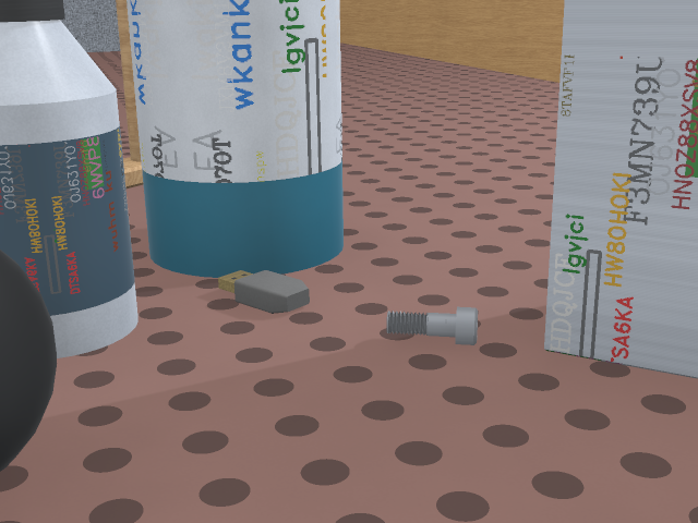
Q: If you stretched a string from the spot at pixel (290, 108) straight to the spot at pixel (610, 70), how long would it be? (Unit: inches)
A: 5.4 inches
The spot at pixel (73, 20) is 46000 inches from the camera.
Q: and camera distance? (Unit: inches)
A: Roughly 156.5 inches. The 46000 inches figure must have the wrong number or unit.
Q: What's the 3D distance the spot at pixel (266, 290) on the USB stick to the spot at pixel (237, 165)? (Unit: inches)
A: 2.2 inches
